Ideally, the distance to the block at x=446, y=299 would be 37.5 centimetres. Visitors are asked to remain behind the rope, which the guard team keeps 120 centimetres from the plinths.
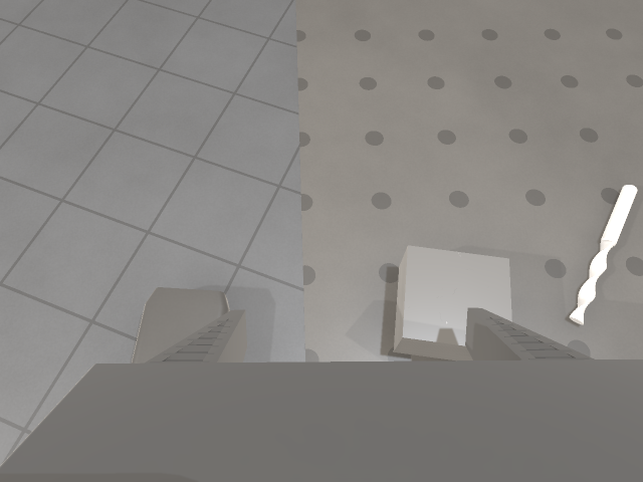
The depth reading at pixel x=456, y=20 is 25.9 centimetres.
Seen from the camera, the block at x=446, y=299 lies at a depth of 16.8 centimetres.
